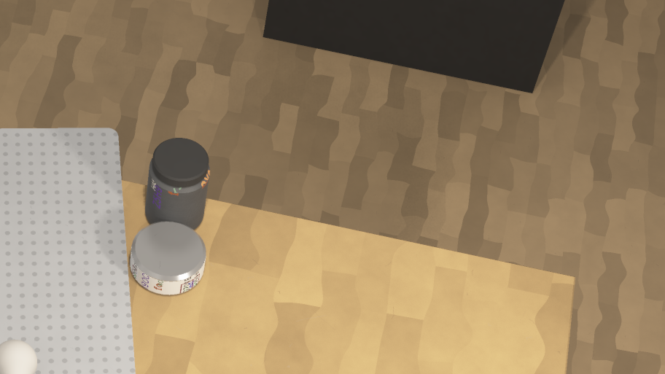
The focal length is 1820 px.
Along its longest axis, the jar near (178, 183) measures 0.1 m.
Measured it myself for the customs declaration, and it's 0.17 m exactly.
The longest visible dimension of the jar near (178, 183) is 0.17 m.
